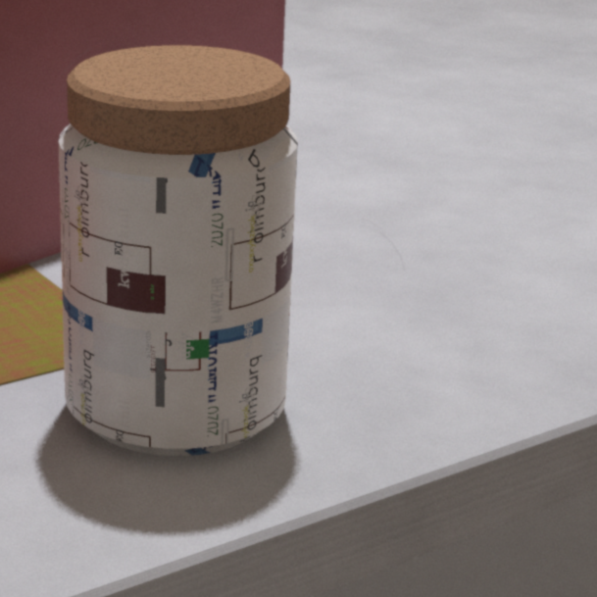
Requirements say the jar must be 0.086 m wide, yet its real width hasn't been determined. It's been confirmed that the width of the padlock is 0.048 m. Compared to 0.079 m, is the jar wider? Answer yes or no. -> no
